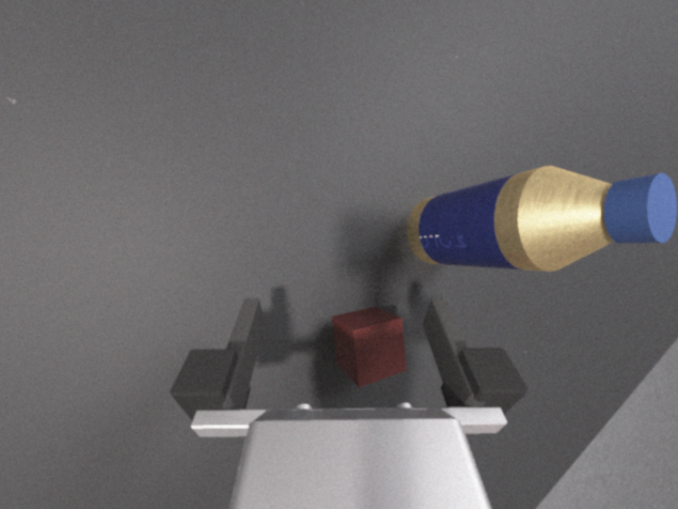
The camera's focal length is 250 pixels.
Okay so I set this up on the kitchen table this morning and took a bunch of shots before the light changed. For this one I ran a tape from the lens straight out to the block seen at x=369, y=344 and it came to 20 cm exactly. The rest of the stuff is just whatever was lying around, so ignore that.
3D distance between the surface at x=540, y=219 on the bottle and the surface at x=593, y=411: 48.8 cm
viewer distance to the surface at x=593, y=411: 42 cm
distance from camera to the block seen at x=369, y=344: 20 cm
